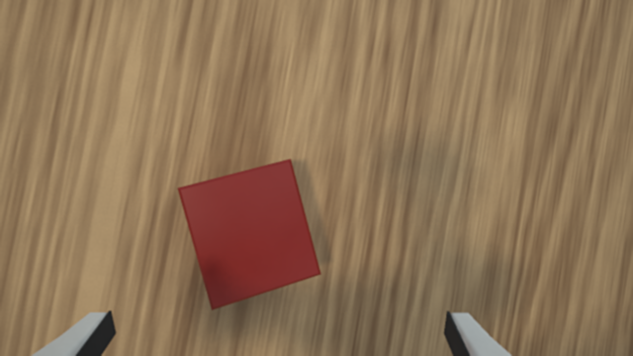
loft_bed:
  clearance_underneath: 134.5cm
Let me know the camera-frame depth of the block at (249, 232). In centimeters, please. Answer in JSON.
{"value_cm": 16.9}
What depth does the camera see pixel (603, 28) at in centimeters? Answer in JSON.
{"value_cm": 24.5}
